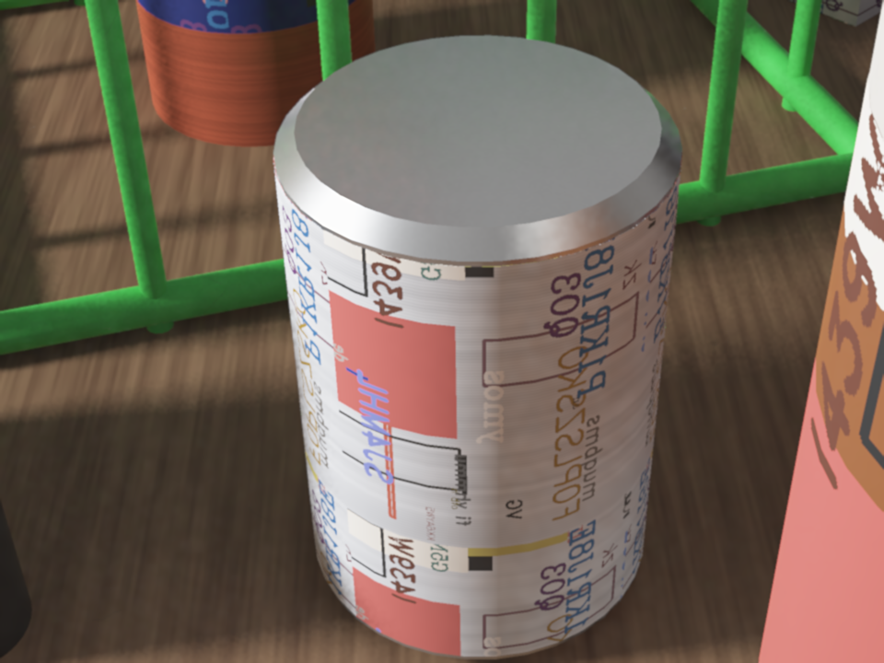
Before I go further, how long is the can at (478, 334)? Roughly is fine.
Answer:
13 cm, roughly.
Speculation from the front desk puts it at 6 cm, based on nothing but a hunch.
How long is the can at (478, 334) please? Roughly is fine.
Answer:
Roughly 13 cm at its longest.
